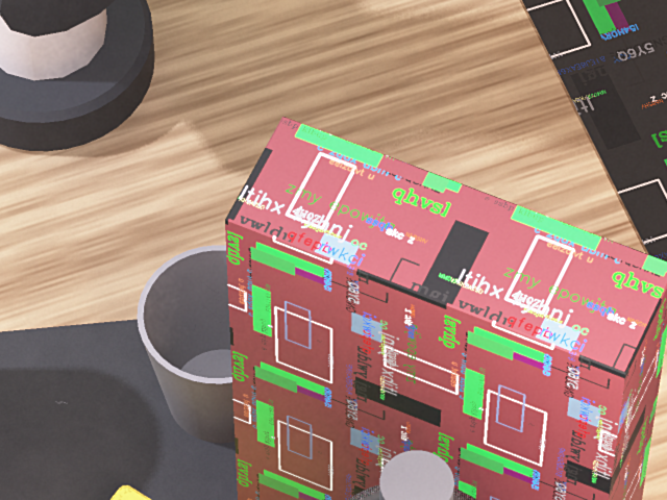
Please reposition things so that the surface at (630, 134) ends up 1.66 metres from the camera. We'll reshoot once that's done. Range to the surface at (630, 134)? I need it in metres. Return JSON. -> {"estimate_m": 2.7}
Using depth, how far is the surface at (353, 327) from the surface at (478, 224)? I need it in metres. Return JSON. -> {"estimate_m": 0.07}
